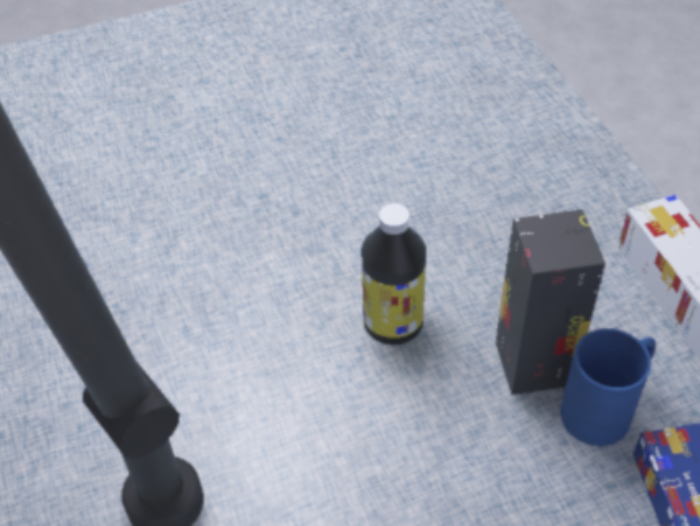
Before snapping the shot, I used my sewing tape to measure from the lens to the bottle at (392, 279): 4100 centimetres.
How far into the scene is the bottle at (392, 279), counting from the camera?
Roughly 103.5 centimetres. The 4100 centimetres figure must have the wrong number or unit.
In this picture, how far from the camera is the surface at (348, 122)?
136.8 centimetres.
